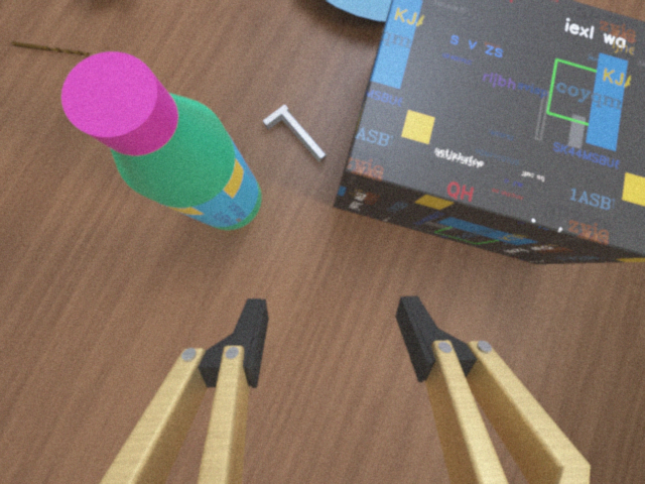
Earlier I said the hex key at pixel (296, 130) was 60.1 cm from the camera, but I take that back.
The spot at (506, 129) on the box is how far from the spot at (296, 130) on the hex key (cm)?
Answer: 13.9
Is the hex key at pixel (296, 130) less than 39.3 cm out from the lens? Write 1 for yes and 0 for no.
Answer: 1
